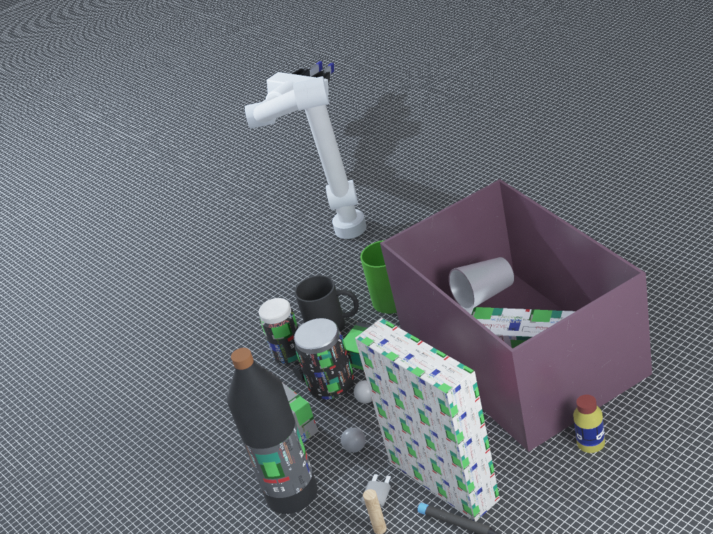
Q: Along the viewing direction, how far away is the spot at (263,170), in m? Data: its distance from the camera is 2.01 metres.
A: 2.01 metres.
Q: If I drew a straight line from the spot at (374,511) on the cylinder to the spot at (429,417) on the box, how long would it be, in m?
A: Approximately 0.14 metres.
